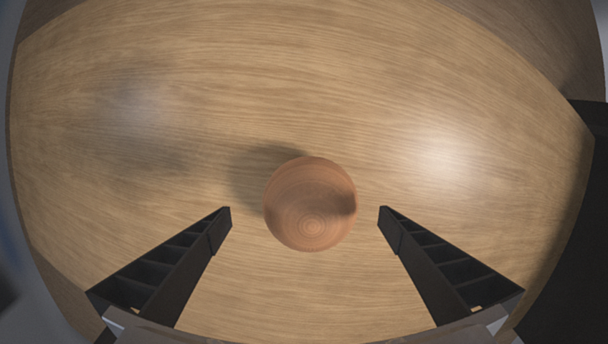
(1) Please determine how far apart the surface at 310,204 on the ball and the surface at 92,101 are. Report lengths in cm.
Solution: 27
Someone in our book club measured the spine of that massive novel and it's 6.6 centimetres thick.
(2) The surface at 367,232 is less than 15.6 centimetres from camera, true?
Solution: No.
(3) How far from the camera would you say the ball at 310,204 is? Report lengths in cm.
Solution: 11.8
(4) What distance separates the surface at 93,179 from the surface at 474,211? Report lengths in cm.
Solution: 45.2
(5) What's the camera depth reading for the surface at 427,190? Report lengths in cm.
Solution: 18.4
